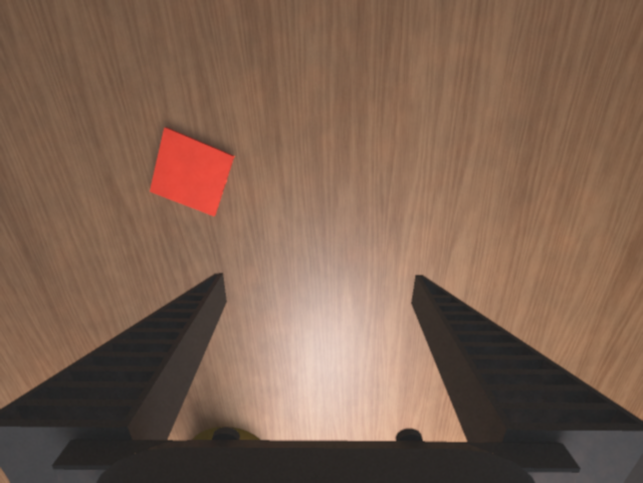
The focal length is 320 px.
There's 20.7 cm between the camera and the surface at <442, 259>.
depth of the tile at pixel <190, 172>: 17.8 cm
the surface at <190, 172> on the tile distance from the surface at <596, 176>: 23.5 cm
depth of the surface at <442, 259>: 20.7 cm
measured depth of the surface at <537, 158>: 18.2 cm
